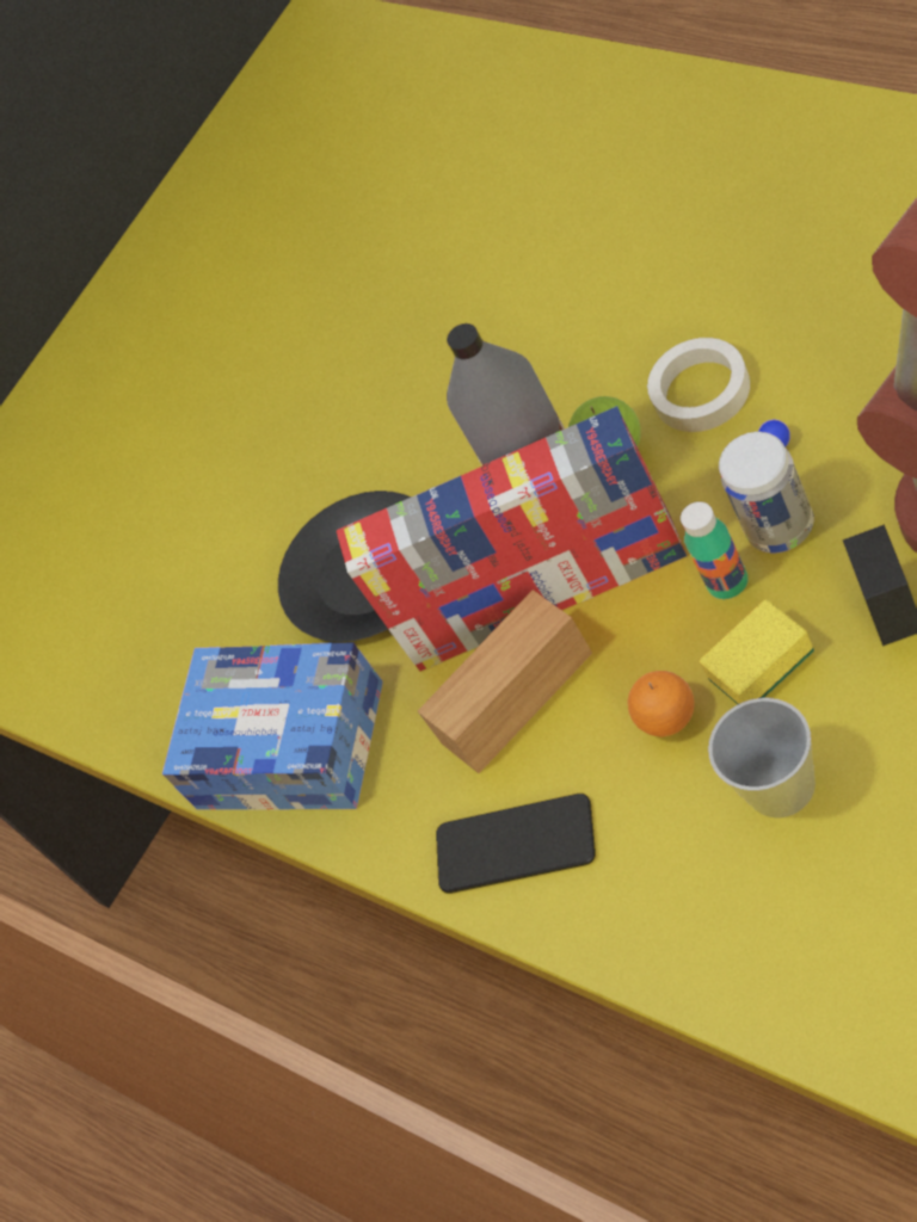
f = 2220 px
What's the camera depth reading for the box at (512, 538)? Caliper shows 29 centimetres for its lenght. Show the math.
Actual size ≈ 29.0 cm, as given
Edges: (373, 604), (652, 480)
Size in the image = sqrt((652 - 373)^2 + (604 - 480)^2) = 305 px
Depth = focal length * actual size / size in the image = 2220 * 29.0 / 305 = 211.1 cm
